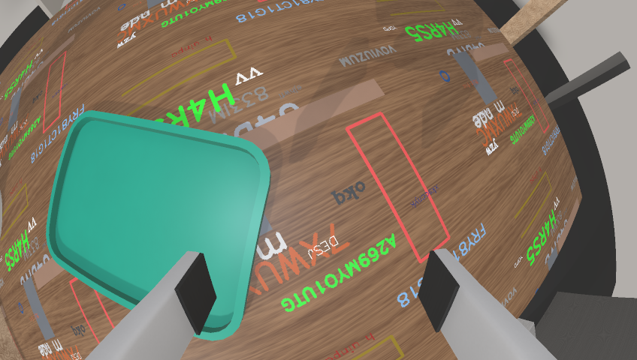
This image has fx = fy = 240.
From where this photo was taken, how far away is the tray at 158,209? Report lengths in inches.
5.7 inches.

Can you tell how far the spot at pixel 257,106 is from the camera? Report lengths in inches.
It's roughly 6.8 inches from the lens.

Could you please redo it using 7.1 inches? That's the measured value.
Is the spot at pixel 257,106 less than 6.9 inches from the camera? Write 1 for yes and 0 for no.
0

